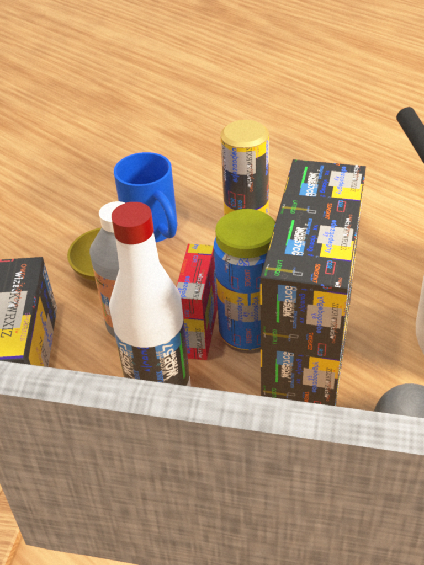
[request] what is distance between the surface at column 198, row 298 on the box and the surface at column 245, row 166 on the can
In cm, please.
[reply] 19 centimetres
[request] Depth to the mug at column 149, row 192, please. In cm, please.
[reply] 82 centimetres
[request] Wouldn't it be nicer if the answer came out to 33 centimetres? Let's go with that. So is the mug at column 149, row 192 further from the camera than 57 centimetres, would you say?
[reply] yes
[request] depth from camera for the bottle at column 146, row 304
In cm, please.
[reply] 58 centimetres
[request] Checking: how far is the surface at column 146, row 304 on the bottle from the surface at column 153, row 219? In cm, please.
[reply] 29 centimetres
